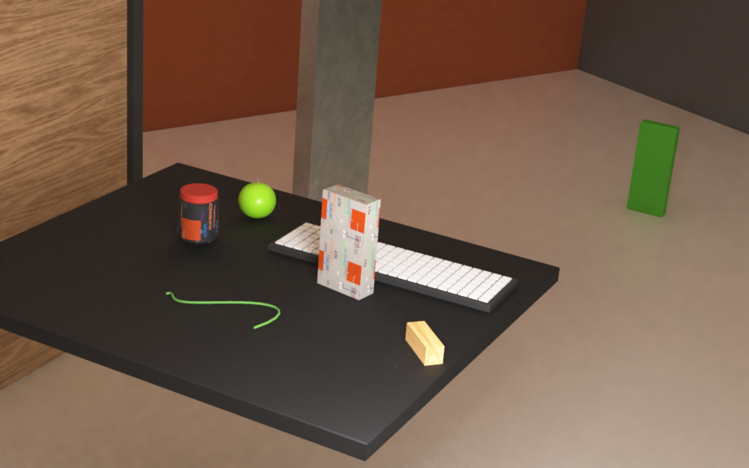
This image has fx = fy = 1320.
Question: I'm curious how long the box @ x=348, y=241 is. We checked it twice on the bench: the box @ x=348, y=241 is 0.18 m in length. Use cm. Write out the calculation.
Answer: True size ≈ 18.0 cm (given)
There's nothing to calculate: the length is 18.0 cm.
